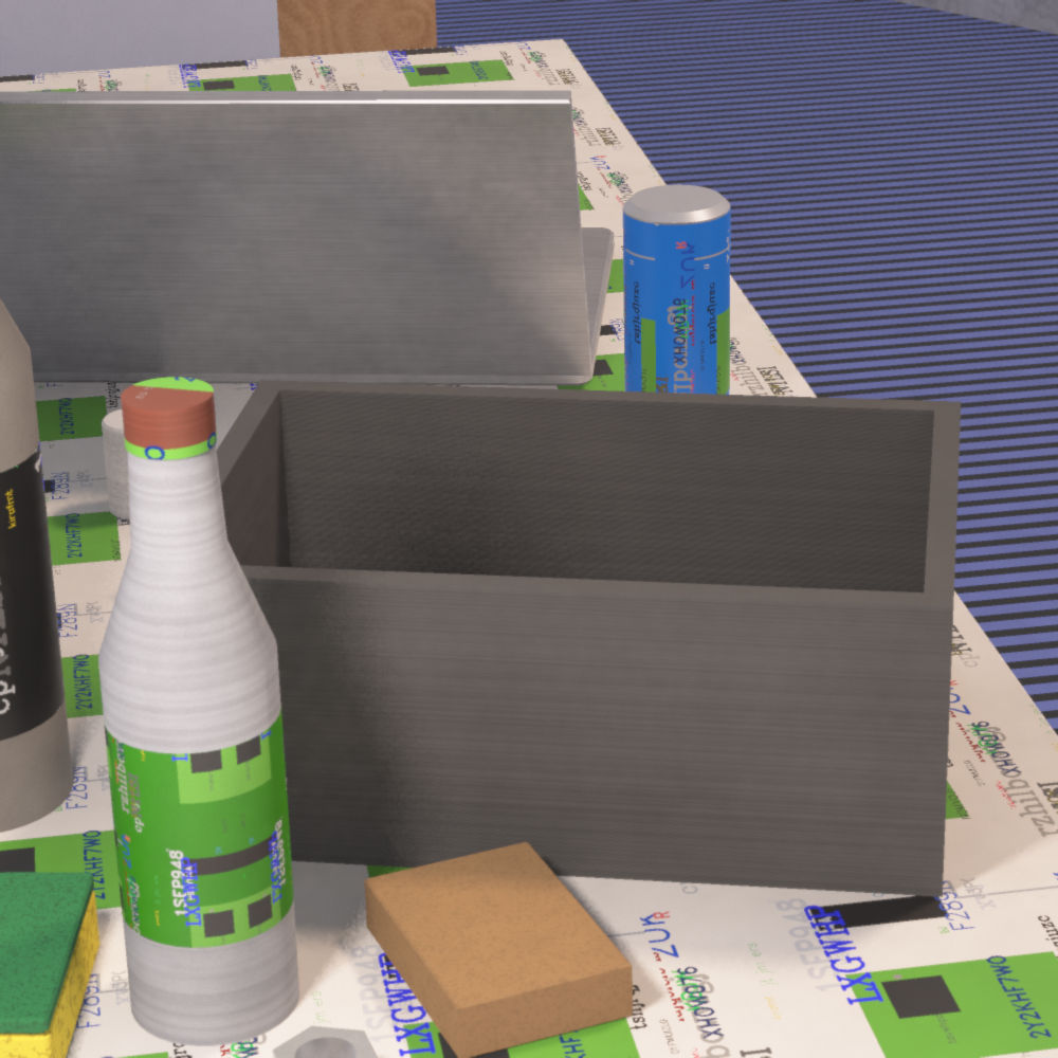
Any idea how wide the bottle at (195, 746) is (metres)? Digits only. 0.059
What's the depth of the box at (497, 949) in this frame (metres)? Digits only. 1.029
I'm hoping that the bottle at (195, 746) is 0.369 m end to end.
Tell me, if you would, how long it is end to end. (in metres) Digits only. 0.235
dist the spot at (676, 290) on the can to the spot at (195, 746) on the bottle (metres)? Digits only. 0.536
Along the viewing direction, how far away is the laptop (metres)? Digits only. 1.496
